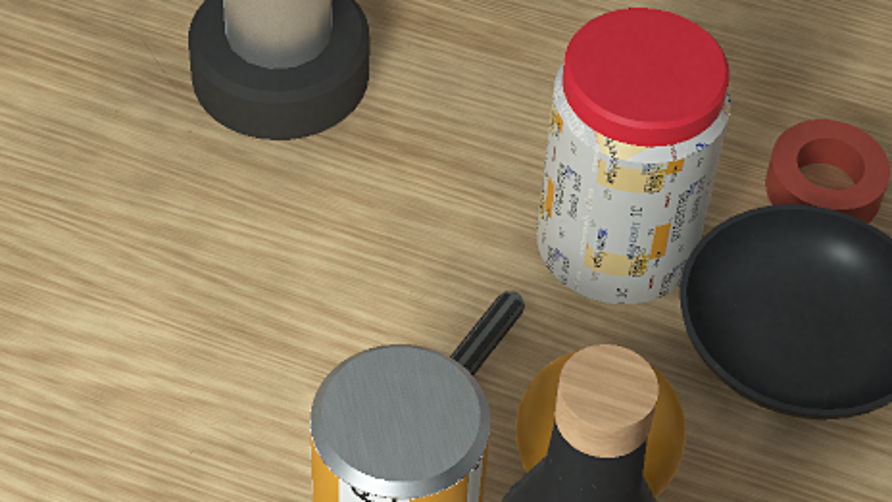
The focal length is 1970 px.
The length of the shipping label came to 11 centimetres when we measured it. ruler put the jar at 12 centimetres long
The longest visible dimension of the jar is 12 centimetres.
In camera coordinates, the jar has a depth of 71.9 centimetres.
